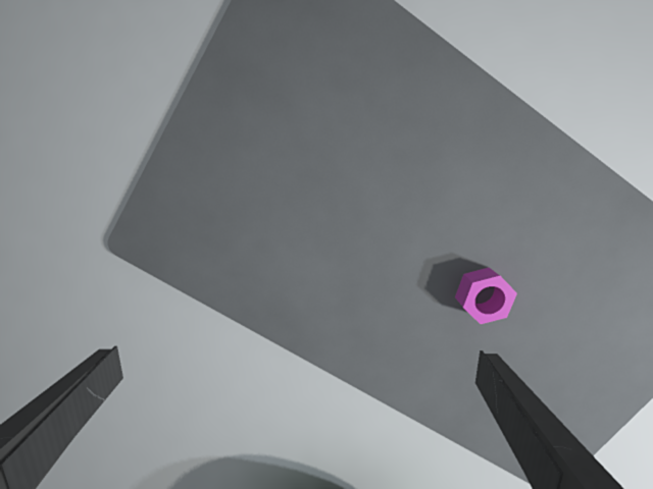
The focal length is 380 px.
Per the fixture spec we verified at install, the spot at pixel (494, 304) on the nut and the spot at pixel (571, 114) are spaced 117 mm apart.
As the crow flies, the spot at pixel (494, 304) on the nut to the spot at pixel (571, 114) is 117 mm.
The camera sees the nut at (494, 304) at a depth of 234 mm.
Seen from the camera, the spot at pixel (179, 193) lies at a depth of 218 mm.
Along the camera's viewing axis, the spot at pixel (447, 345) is 250 mm out.
